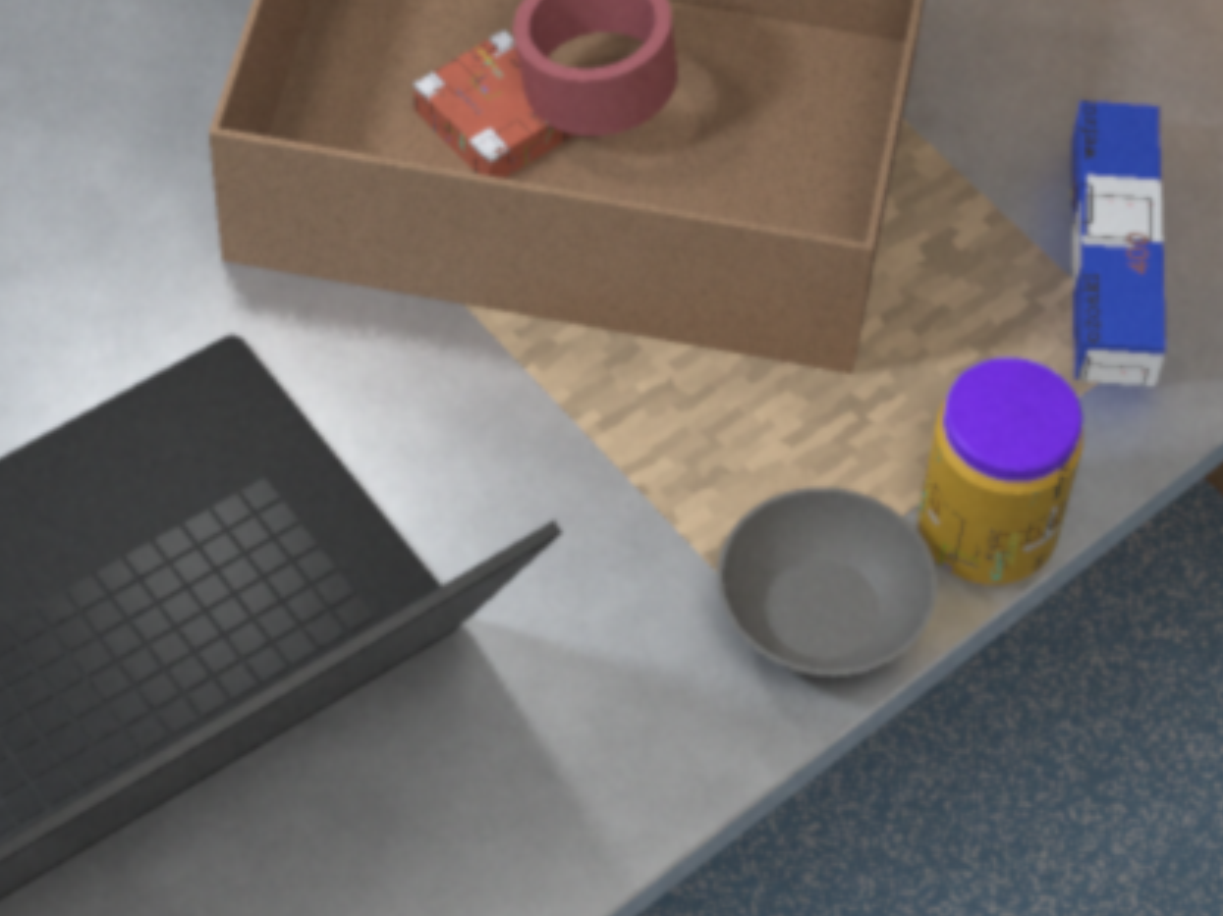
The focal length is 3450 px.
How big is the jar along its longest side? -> Approx. 0.13 metres.
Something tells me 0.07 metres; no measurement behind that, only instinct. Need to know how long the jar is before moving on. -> Approx. 0.13 metres.
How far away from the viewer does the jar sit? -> Approx. 1.85 metres.
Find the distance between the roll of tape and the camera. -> Approx. 2.1 metres.
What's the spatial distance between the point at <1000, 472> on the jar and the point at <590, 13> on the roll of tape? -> Approx. 0.43 metres.
